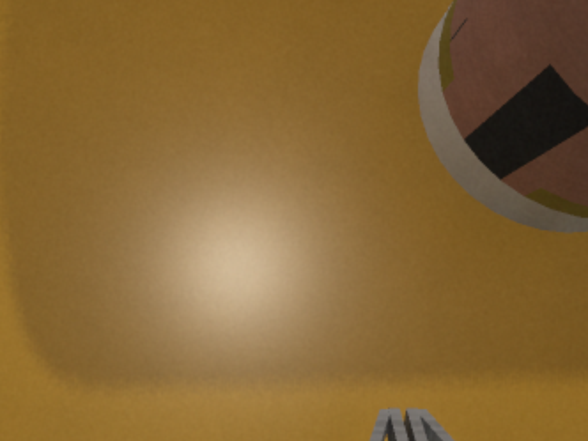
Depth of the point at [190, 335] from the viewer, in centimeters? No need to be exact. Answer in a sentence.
The z-distance from the camera to the point at [190, 335] is 13 cm.
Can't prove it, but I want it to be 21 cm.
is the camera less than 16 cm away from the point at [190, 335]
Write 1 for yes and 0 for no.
1
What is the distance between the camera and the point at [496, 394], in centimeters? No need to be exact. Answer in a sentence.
The camera is separated from the point at [496, 394] by 14 cm.
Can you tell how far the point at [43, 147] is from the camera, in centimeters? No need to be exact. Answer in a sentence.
The point at [43, 147] sits 14 cm from the camera.
